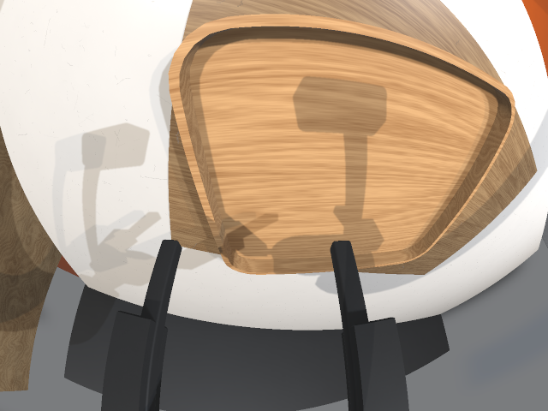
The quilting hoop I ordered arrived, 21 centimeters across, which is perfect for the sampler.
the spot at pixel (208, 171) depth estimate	14 centimeters.
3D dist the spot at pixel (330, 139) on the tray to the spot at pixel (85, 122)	18 centimeters.
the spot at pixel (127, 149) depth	13 centimeters.
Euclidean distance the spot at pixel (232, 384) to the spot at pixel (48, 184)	58 centimeters.
